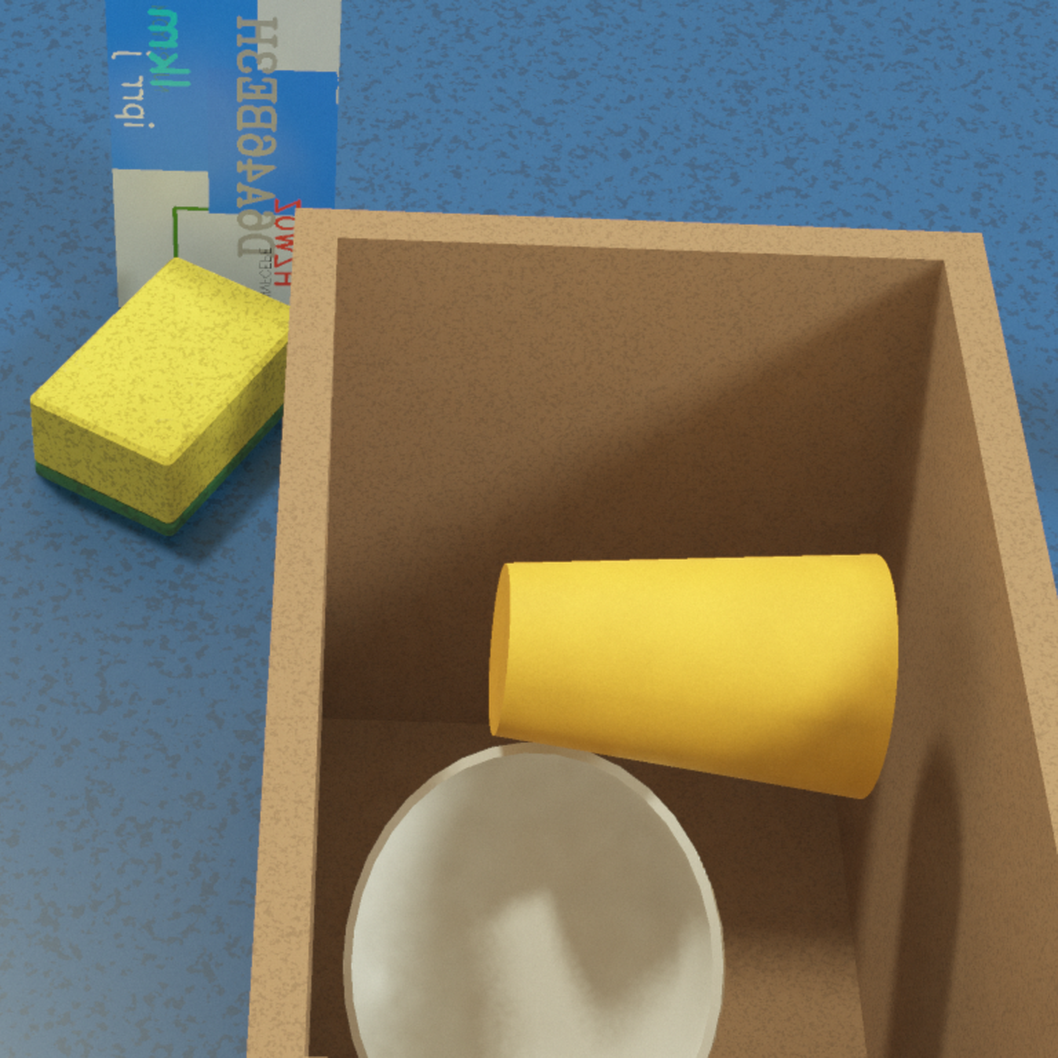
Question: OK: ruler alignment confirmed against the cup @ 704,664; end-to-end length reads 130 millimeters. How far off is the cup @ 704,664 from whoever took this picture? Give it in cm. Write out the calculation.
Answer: Actual size: about 13.0 cm (given)
Opposite edges: (489, 676), (896, 676)
Size in pixels = 896 - 489 = 407 px
Focal length: about 2740 px
Depth = focal length * actual size / size in pixels = 2740 * 13.0 / 407 = 87.5 cm
